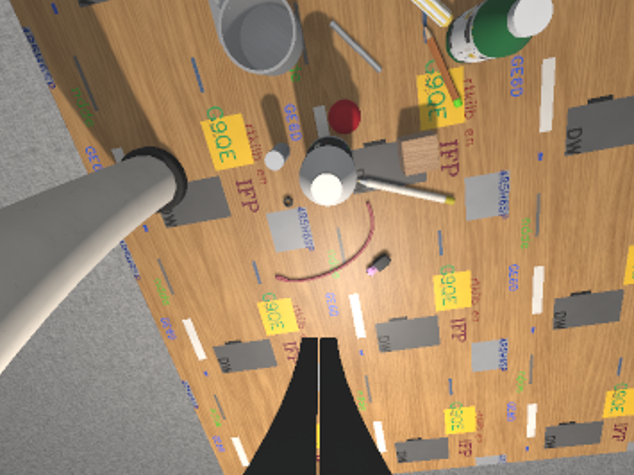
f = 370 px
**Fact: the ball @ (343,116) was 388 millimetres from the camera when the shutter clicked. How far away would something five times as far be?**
It works out to 1940 millimetres.

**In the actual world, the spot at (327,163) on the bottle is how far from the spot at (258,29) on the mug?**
It comes to 177 millimetres.

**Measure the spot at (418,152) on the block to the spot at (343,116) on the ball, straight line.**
I get 88 millimetres.

